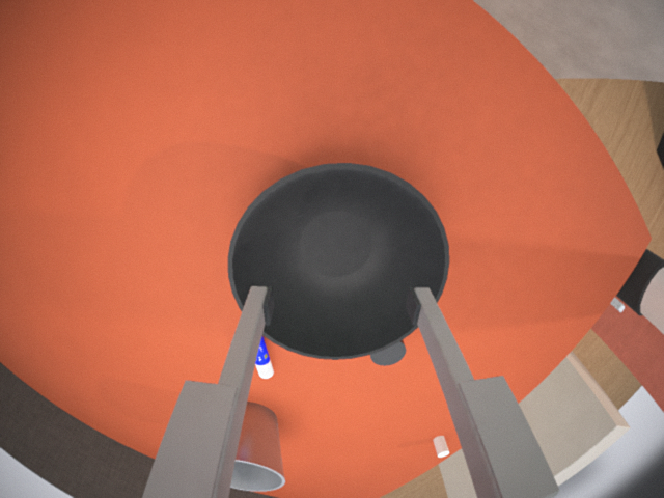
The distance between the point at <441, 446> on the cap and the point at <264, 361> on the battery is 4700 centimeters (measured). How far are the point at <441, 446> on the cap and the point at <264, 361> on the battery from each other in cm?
About 28.5 centimeters, going by the photo. Is 4700 centimeters a typo?
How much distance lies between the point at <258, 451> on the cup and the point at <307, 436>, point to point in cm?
around 11.2 centimeters
